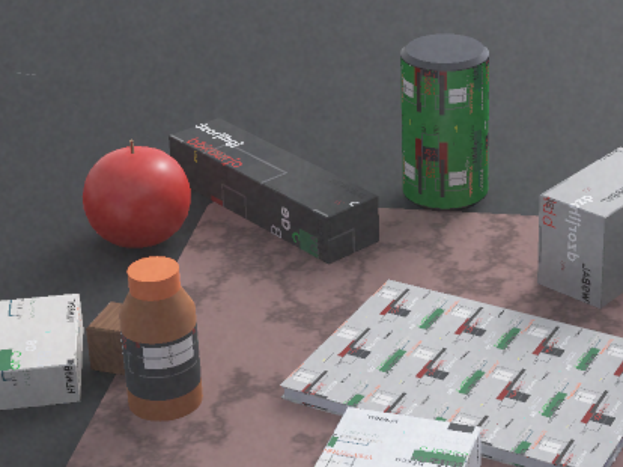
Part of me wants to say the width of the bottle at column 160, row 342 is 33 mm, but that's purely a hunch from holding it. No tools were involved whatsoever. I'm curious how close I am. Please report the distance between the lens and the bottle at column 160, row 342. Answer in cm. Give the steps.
Physical size ≈ 4.4 cm
Endpoints: (123, 342), (197, 335)
Size in pixels = √((197 - 123)² + (342 - 335)²) = 74 px
Focal length ≈ 1580 px
Distance = focal length × physical size / size in pixels = 1580 × 4.4 / 74 = 93.9 cm
